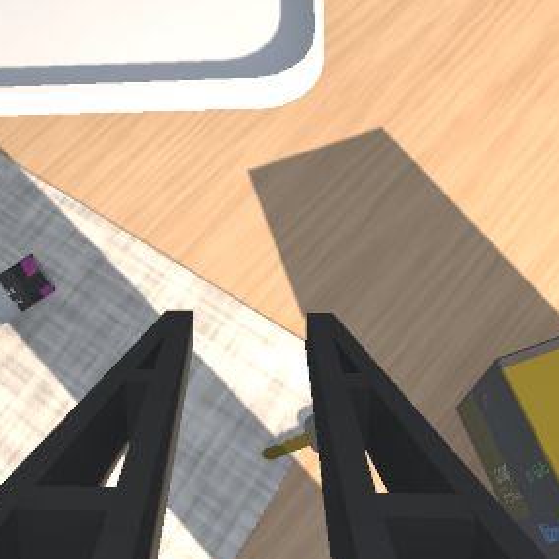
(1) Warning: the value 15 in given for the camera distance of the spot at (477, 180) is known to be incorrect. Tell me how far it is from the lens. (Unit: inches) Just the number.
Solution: 17
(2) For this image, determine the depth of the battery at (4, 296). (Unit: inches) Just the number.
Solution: 15
